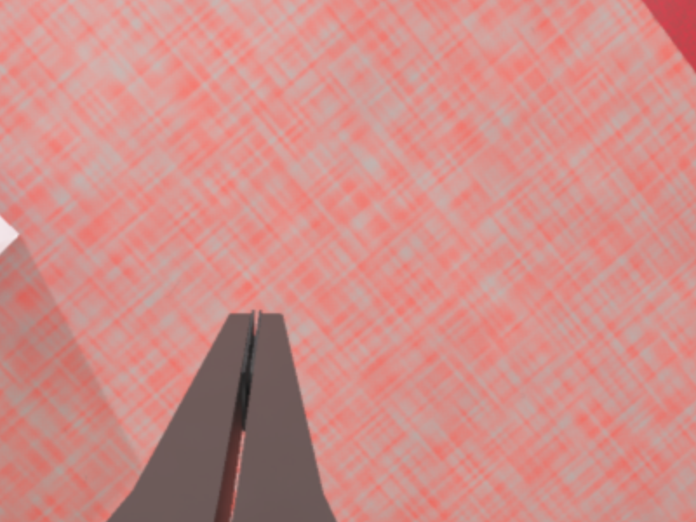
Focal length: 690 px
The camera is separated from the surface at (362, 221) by 298 millimeters.
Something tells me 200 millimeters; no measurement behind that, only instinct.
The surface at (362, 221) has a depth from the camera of 298 millimeters.
